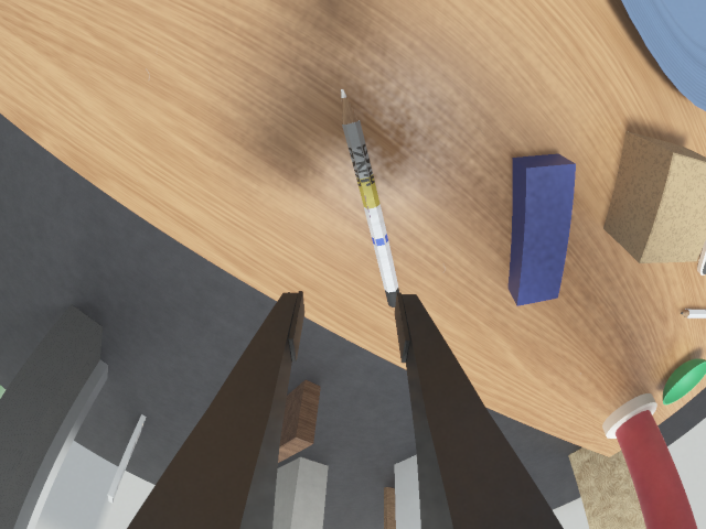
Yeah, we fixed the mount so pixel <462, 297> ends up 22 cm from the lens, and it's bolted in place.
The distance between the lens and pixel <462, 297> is 22 cm.
